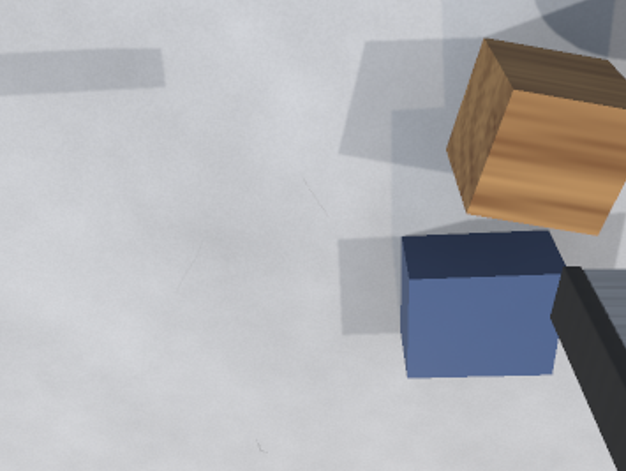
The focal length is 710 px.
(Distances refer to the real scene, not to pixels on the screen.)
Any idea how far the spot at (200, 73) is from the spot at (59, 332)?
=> ~10.1 cm
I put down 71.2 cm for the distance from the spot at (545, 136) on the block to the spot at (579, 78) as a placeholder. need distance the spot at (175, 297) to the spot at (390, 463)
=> ~10.1 cm
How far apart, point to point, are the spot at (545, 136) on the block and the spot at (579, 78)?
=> ~1.8 cm
